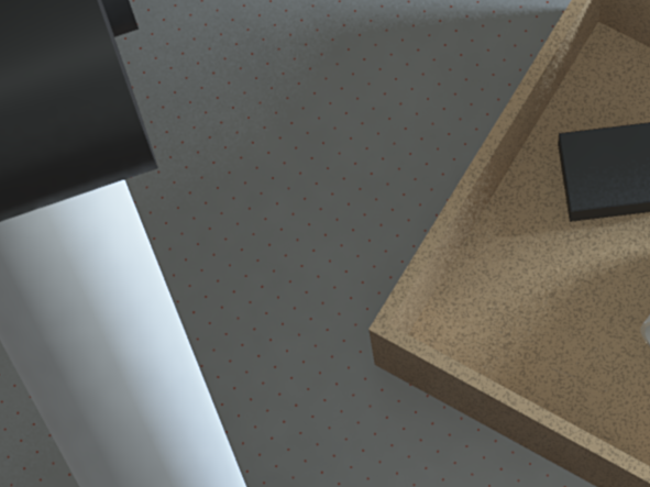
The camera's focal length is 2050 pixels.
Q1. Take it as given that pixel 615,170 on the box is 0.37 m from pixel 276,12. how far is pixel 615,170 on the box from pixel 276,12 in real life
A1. 0.37 m

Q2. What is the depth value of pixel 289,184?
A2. about 1.93 m

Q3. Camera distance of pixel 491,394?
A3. about 1.74 m

